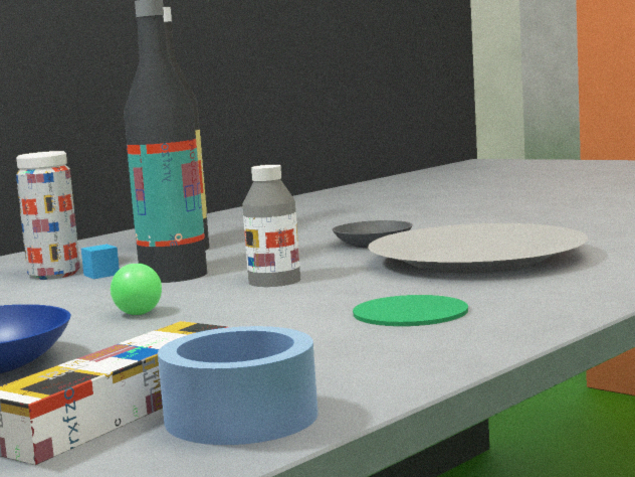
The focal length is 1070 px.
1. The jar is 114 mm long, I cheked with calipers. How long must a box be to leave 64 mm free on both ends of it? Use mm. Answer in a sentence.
It works out to 242 mm.
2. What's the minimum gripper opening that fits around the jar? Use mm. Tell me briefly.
47 mm
